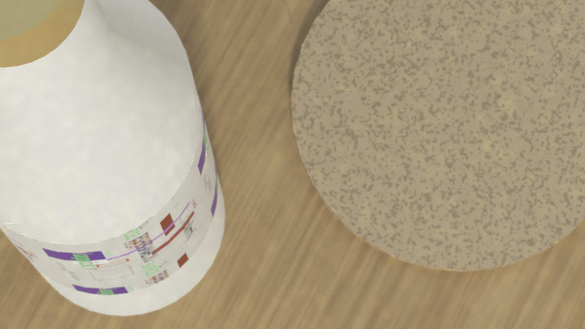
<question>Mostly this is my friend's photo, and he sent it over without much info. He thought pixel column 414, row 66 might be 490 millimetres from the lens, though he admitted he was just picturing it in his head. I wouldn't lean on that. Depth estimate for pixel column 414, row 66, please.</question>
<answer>555 millimetres</answer>
